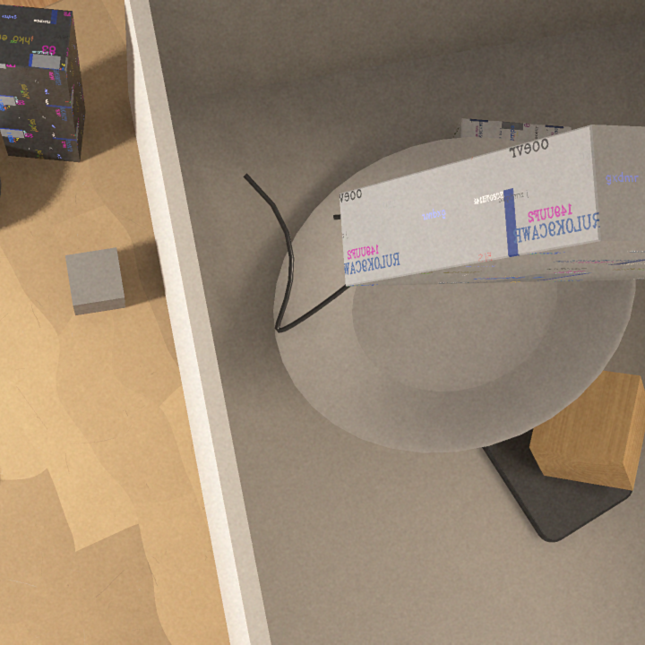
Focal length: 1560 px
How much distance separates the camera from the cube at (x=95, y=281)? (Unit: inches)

Somewhere near 40.5 inches.

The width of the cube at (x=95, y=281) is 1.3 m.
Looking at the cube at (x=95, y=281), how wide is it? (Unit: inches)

1.3 m can't be right. It looks like about 1.3 inches.

